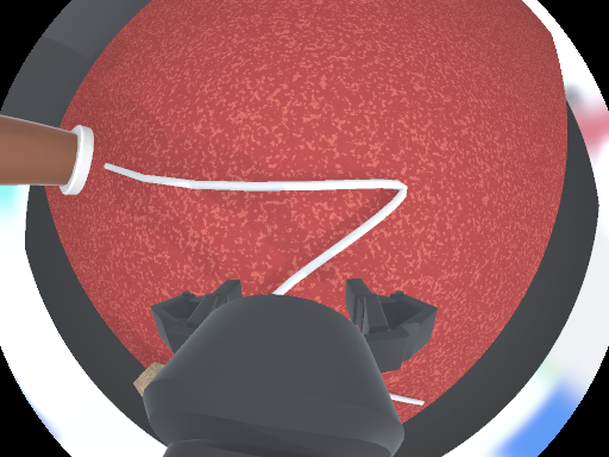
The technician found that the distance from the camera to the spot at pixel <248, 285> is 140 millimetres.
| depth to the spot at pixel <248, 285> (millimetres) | 140 |
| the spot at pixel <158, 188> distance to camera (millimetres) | 136 |
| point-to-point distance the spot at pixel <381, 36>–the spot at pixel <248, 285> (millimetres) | 246 |
